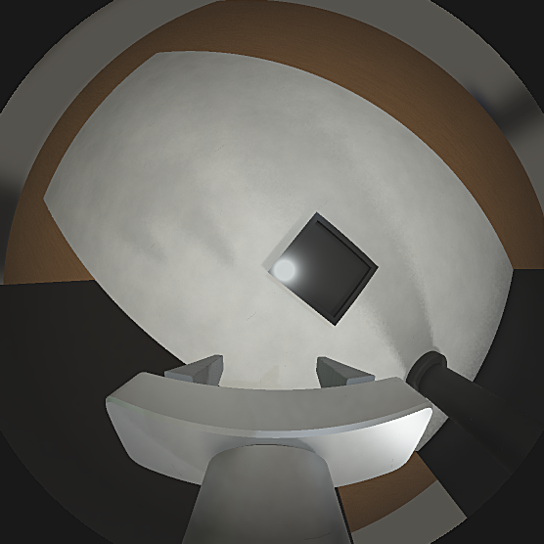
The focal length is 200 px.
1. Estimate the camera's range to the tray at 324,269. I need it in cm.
The depth is 23.2 cm.
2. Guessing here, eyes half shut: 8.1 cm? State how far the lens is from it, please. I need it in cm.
It's roughly 23.2 cm from the lens.
